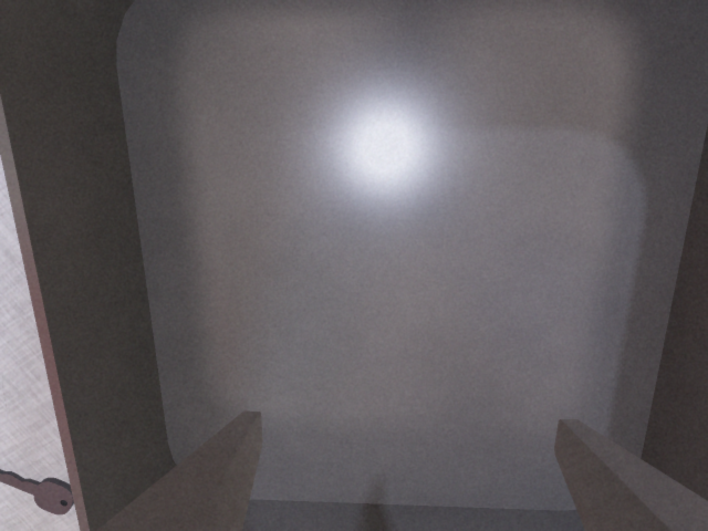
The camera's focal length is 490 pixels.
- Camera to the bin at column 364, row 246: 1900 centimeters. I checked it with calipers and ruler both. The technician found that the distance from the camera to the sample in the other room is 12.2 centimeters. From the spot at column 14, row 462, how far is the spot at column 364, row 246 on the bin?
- 22 centimeters
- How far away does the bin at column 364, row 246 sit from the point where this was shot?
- 1900 centimeters can't be right. It looks like about 21 centimeters.
